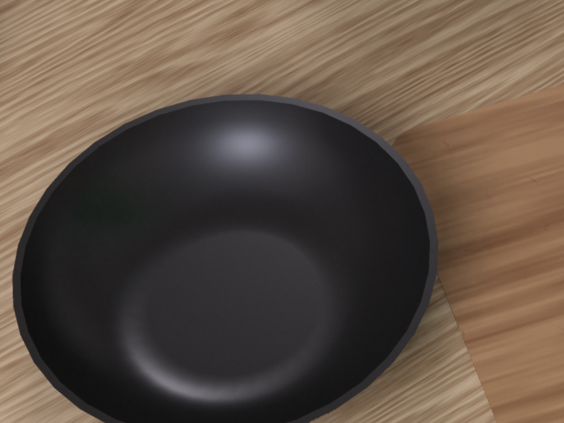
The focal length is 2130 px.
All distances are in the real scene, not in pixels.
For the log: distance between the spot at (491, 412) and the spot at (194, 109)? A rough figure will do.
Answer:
17 centimeters
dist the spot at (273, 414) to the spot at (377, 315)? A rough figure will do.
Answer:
5 centimeters
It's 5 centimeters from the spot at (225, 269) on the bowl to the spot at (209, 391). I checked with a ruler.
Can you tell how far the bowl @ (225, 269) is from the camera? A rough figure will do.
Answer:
74 centimeters
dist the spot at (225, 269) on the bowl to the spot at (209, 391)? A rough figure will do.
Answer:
5 centimeters
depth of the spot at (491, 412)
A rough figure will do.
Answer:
70 centimeters
